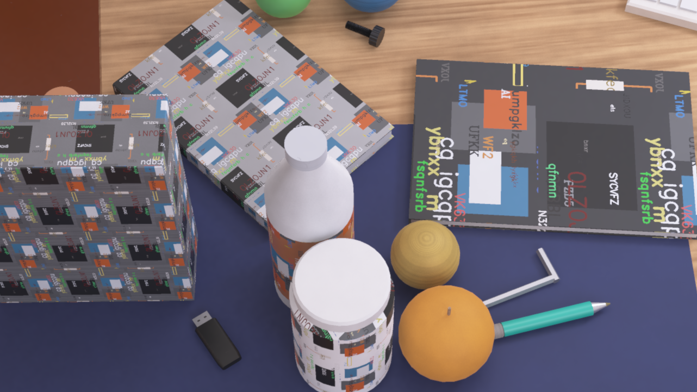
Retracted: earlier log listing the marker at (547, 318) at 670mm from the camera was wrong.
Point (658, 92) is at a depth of 1217mm.
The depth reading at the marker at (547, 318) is 1104mm.
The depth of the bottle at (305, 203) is 982mm.
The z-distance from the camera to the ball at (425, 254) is 1087mm.
